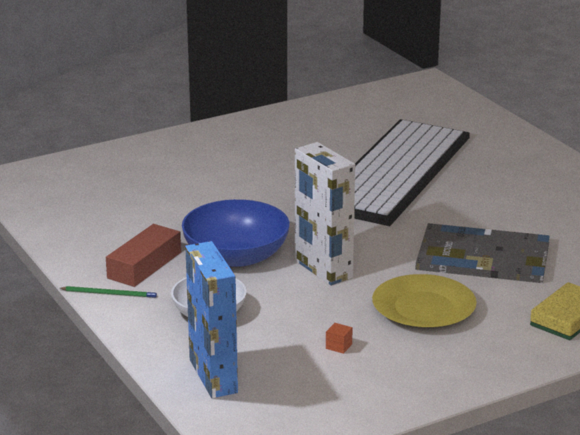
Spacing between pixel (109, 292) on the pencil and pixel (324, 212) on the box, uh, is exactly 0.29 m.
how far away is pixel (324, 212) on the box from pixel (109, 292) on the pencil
0.29 m

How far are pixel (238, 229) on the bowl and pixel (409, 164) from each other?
roughly 0.32 m

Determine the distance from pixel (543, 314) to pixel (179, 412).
roughly 0.47 m

